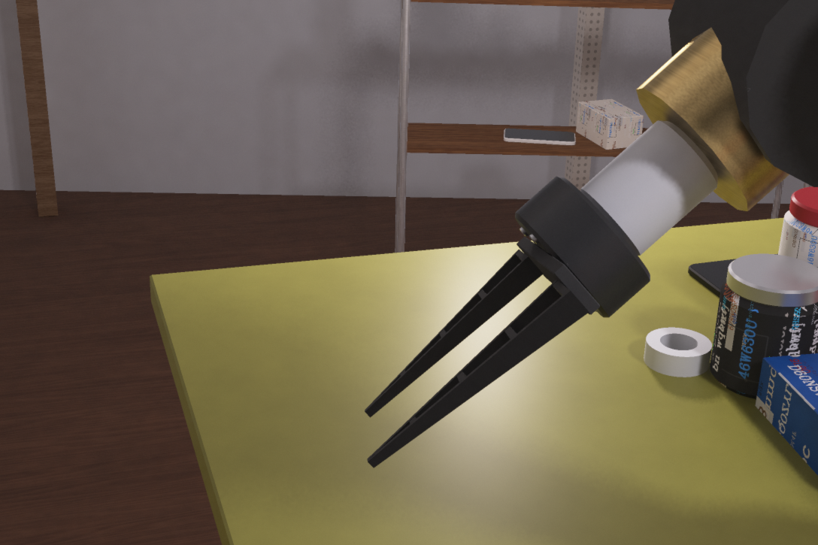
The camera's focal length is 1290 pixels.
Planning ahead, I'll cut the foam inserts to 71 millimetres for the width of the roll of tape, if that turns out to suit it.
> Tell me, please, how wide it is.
53 millimetres
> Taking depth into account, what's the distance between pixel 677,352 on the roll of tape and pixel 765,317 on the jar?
92 millimetres
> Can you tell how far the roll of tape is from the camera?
1069 millimetres
